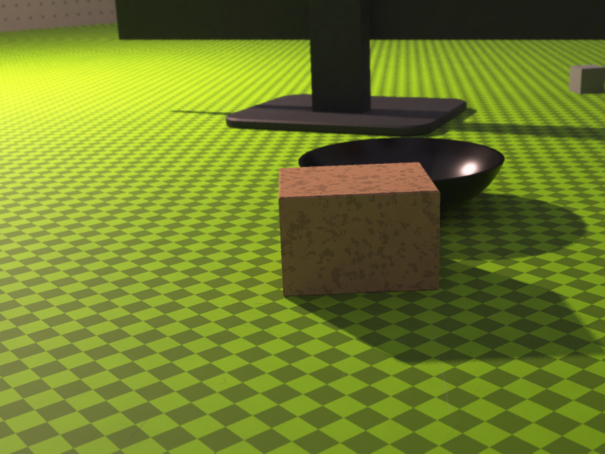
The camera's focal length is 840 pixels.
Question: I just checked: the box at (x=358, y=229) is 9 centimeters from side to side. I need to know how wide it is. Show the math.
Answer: Real size = 9.0 cm (your figure)
So the width is 9.0 cm.
